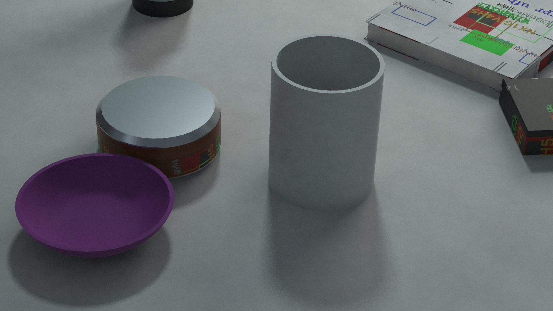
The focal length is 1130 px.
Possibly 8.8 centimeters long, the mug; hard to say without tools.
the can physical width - 8.3 centimeters
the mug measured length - 11.6 centimeters
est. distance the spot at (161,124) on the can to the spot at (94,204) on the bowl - 7 centimeters
